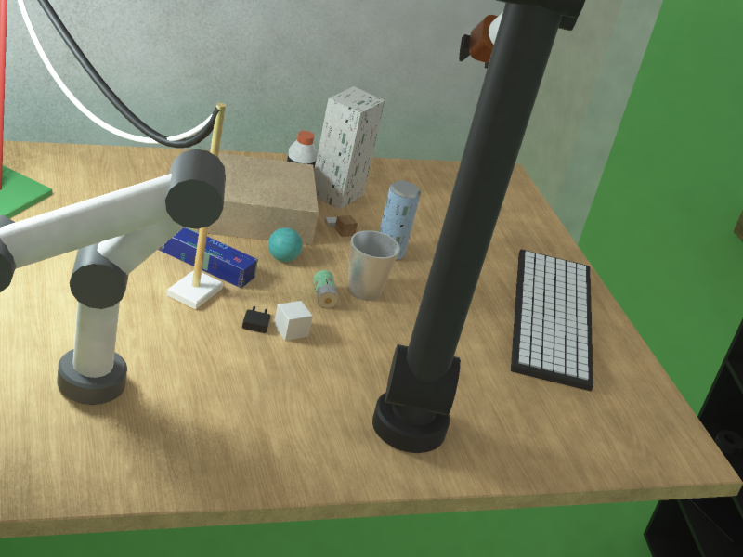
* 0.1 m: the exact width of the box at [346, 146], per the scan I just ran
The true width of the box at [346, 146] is 0.1 m.
